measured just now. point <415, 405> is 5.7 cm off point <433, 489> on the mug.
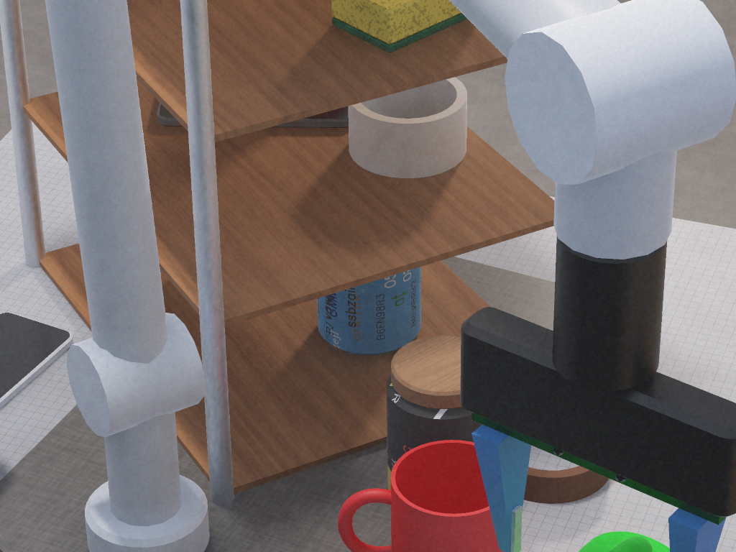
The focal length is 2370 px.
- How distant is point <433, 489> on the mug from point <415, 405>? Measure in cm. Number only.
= 5.7
